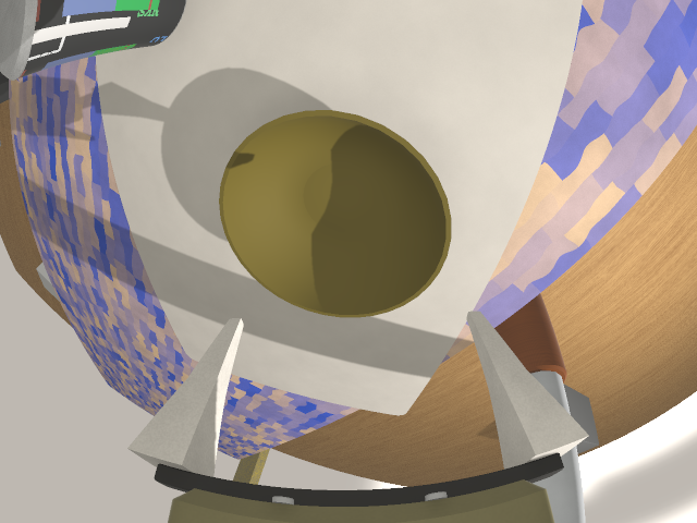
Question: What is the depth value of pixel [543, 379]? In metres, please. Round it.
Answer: 0.25 m

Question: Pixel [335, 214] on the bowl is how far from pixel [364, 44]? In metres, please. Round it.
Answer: 0.12 m

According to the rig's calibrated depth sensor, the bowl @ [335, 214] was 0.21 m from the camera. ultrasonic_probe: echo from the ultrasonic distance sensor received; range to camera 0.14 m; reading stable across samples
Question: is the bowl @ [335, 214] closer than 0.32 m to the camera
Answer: Yes

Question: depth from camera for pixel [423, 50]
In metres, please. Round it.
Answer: 0.13 m

